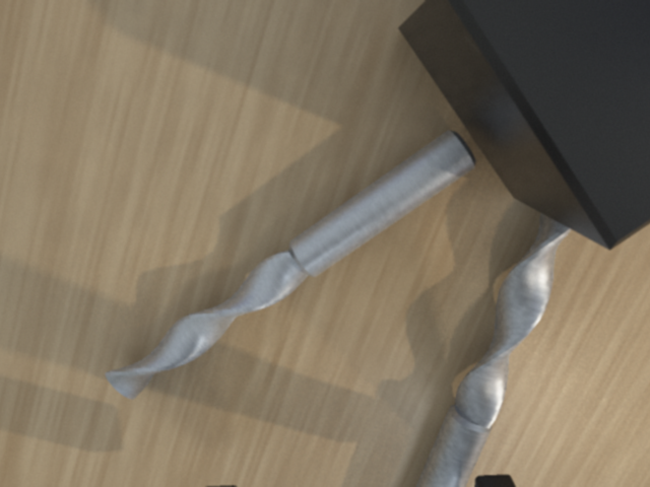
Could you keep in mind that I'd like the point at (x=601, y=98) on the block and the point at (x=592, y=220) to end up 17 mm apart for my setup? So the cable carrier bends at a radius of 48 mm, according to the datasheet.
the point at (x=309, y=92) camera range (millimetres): 104
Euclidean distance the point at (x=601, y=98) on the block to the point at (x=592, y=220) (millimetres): 16
